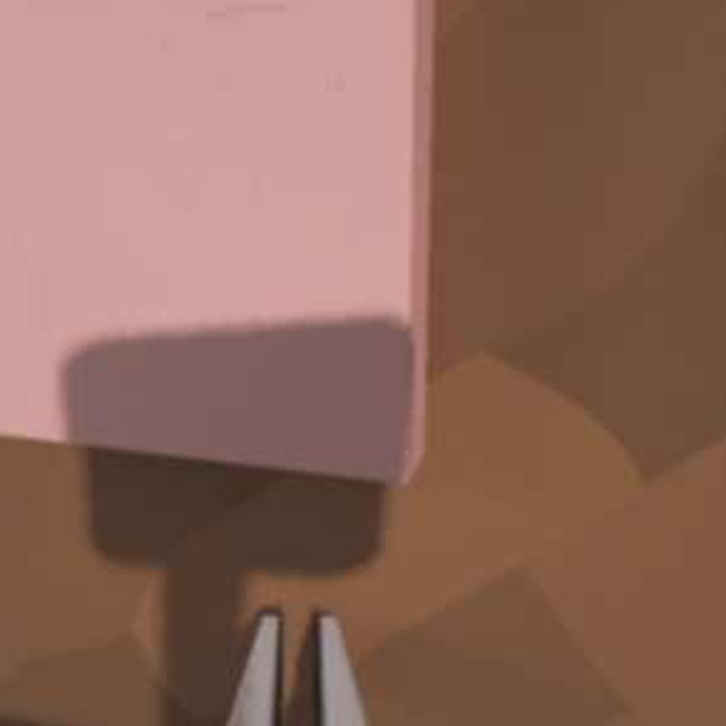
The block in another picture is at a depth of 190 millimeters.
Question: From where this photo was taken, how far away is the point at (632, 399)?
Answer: 83 millimeters

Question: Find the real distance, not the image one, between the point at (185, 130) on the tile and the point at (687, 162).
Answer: 55 millimeters

